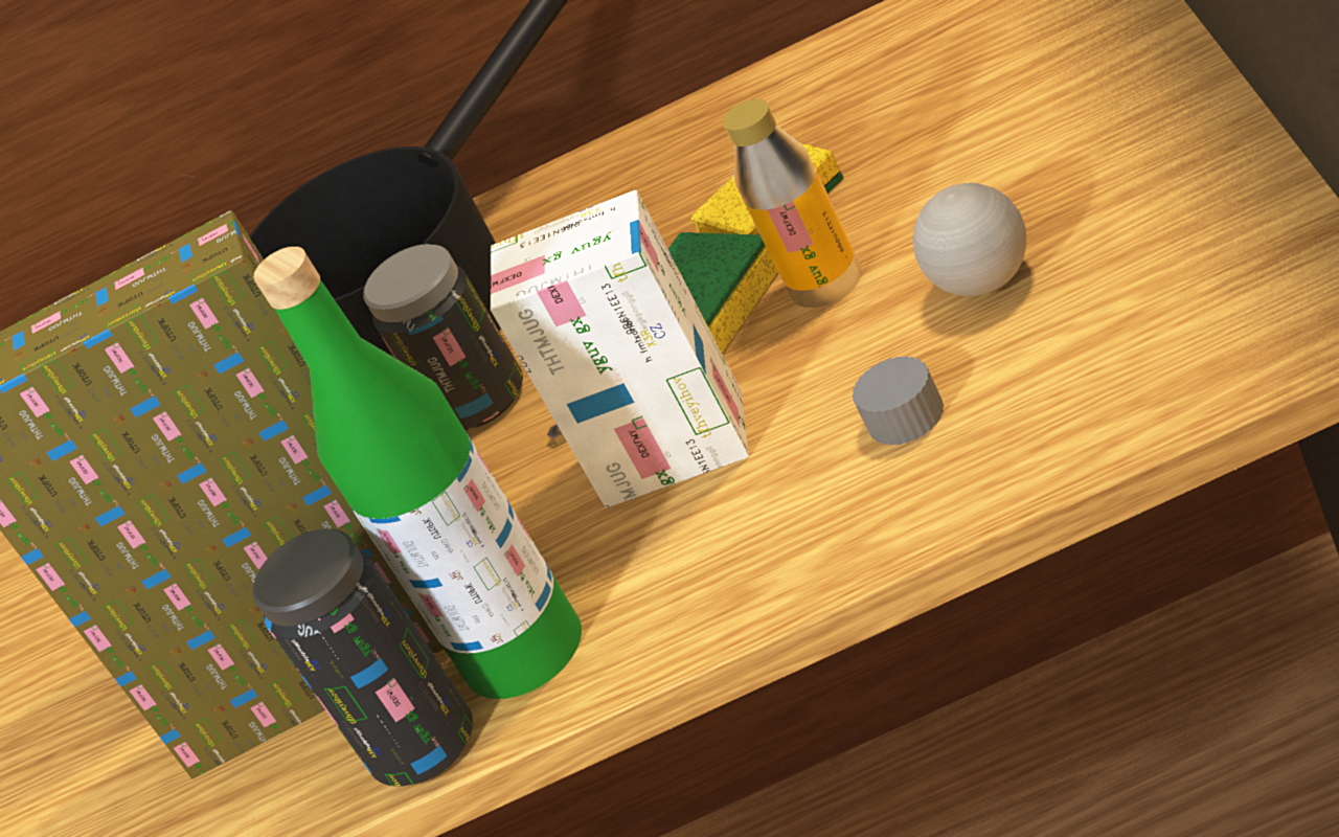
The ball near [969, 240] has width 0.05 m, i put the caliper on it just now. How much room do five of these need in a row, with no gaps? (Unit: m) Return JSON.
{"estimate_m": 0.25}
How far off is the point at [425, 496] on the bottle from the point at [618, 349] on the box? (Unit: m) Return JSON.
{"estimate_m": 0.13}
